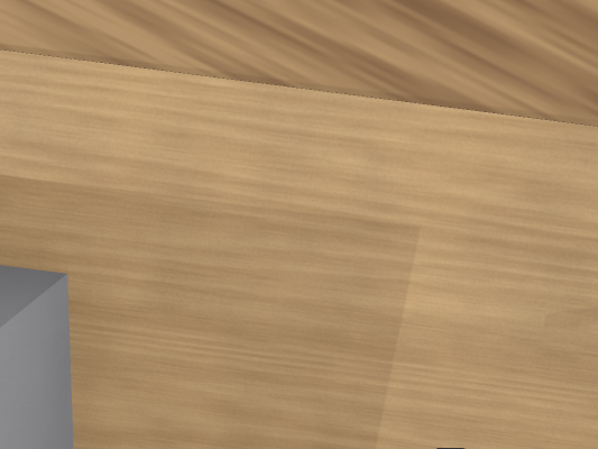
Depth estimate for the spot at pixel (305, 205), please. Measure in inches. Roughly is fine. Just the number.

6

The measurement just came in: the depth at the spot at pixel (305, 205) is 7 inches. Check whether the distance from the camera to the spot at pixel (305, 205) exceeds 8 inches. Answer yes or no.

No

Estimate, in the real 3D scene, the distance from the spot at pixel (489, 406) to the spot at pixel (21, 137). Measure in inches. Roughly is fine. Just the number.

8

